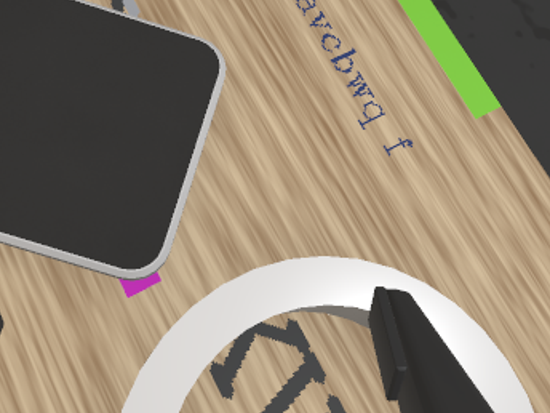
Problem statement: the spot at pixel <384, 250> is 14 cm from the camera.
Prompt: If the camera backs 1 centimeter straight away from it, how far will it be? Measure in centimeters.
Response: 15 centimeters

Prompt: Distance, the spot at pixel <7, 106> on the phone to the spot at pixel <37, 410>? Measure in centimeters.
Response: 6.5 centimeters

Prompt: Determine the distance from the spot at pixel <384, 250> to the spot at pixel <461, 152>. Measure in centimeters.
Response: 3.4 centimeters

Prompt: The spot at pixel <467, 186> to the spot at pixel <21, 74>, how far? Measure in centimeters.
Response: 11.1 centimeters

